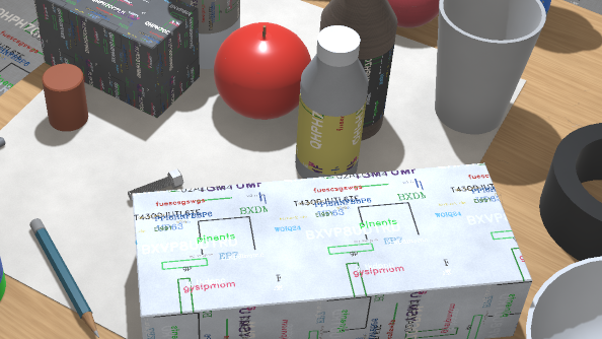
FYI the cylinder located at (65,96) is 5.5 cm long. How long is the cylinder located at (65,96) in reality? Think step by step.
Real size ≈ 5.5 cm, as given
There's nothing to calculate: the length is 5.5 cm.
